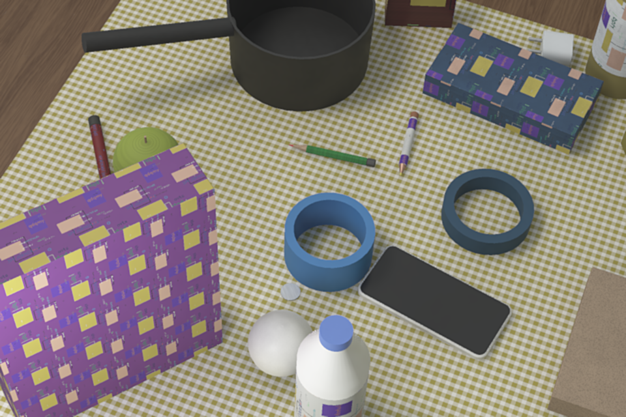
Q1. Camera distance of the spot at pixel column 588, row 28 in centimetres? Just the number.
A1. 288.2

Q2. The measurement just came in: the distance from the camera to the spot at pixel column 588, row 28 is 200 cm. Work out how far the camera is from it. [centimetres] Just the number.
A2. 200

